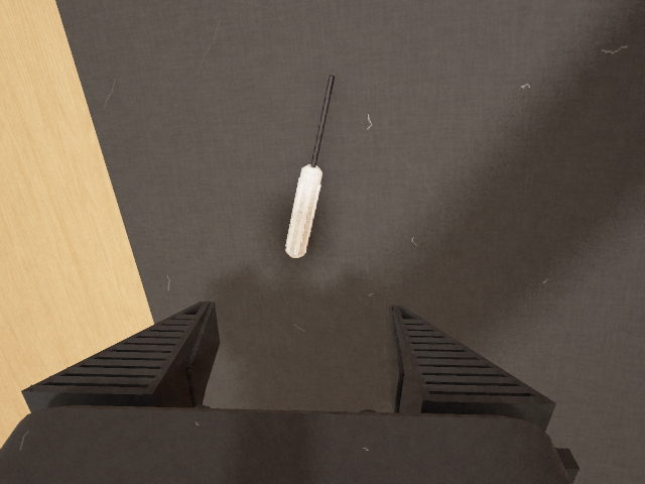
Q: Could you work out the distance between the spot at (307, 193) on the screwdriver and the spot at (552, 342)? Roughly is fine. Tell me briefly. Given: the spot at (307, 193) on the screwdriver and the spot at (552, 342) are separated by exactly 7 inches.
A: From what you told me, 7 inches.
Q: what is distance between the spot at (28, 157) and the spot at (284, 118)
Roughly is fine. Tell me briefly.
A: I get 58 inches.
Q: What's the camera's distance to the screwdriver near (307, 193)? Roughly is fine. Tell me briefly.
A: The camera is 11 inches from the screwdriver near (307, 193).
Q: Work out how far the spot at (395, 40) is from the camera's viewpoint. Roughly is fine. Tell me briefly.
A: That's 9 inches.
